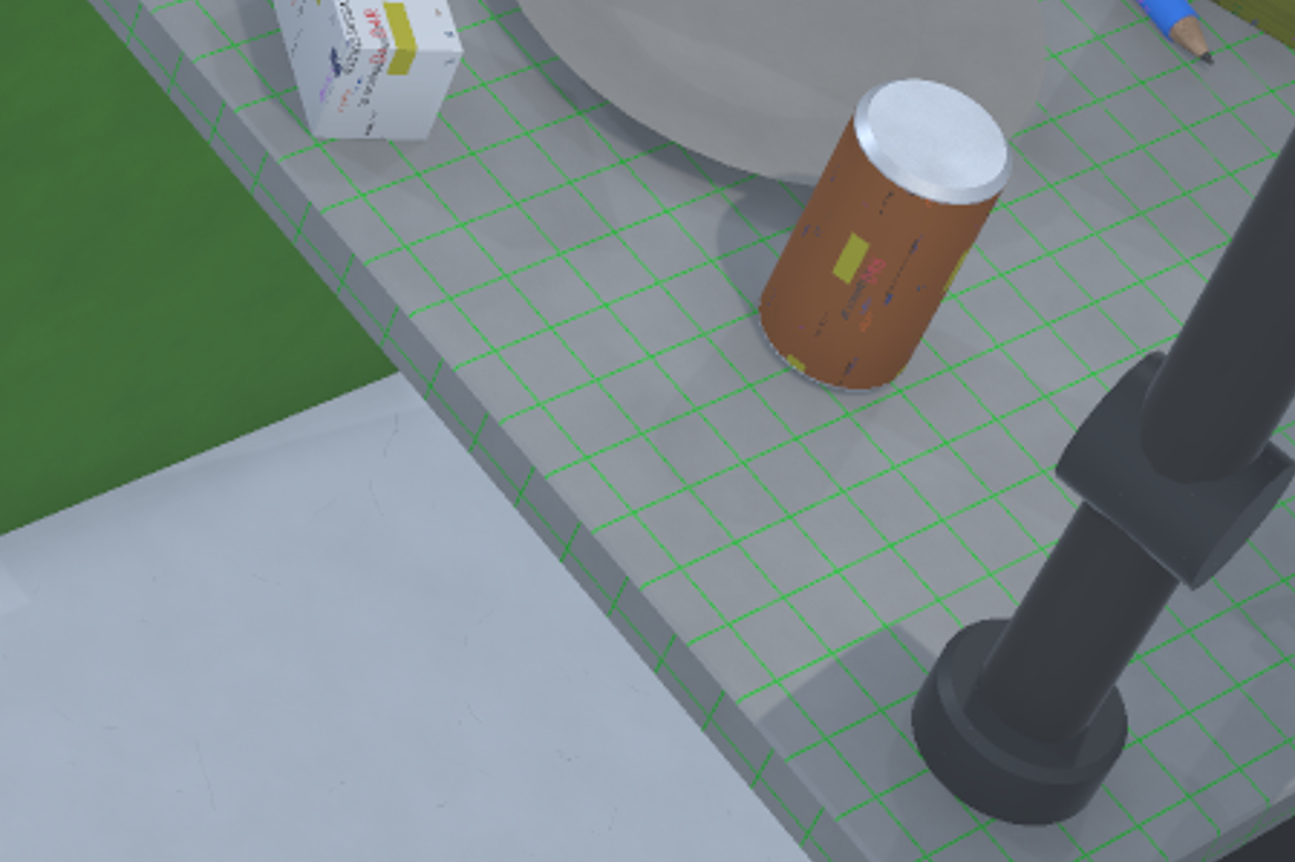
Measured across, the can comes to 0.06 m.
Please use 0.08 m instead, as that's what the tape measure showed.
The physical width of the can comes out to 0.08 m.
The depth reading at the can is 2.28 m.
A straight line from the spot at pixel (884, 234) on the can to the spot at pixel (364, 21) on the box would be 0.29 m long.
